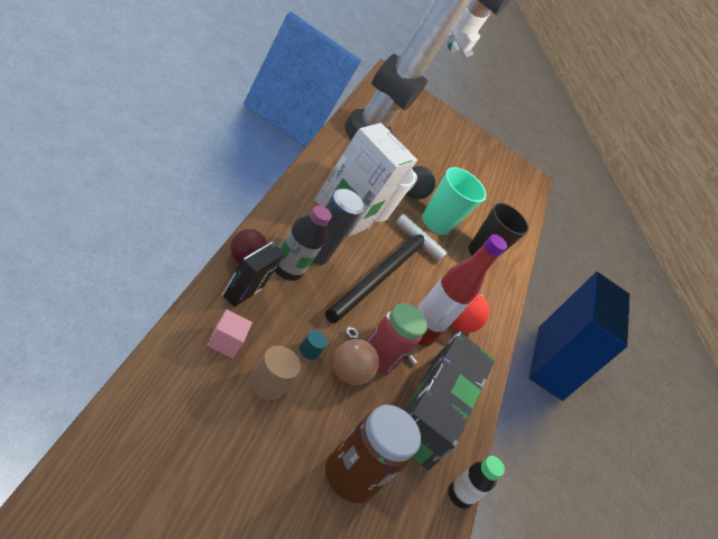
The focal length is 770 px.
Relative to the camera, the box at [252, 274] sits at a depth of 1.082 m.
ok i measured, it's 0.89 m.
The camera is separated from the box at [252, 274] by 0.89 m.
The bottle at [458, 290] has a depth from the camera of 0.973 m.
